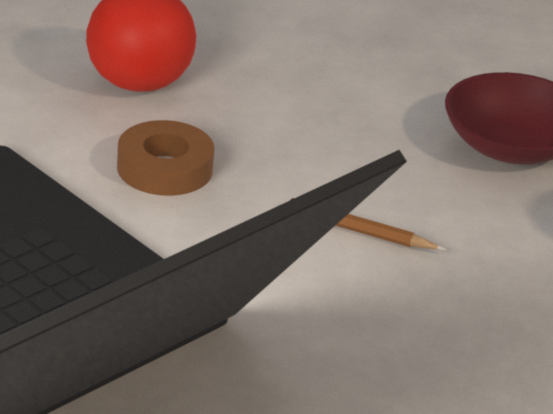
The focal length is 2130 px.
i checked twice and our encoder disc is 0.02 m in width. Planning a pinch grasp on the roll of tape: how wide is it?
approximately 0.07 m
